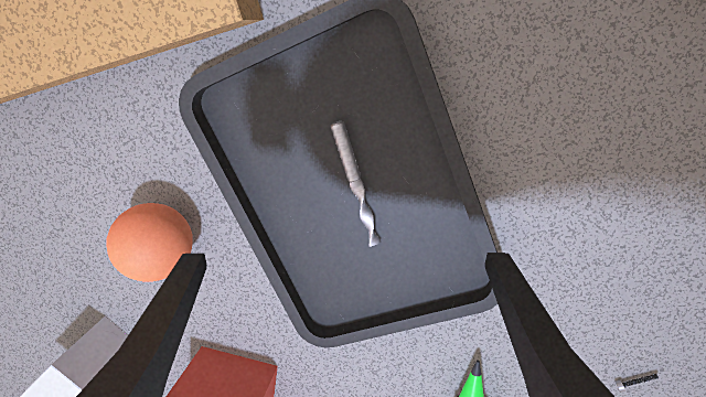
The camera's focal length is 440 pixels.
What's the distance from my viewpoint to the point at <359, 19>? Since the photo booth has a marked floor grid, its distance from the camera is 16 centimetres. That's given as 16 centimetres.
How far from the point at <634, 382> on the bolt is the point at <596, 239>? It comes to 7 centimetres.
